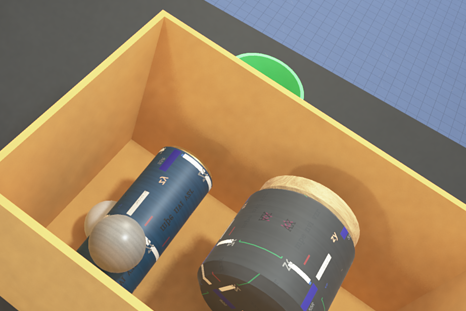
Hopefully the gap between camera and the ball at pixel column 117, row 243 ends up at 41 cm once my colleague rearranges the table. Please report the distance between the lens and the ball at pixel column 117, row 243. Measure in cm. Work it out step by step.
Physical size: about 3.8 cm
Opposite edges: (88, 243), (145, 243)
Size in the image = 145 - 88 = 57 px
Focal length: about 560 px
Distance = focal length * physical size / size in the image = 560 * 3.8 / 57 = 37.3 cm
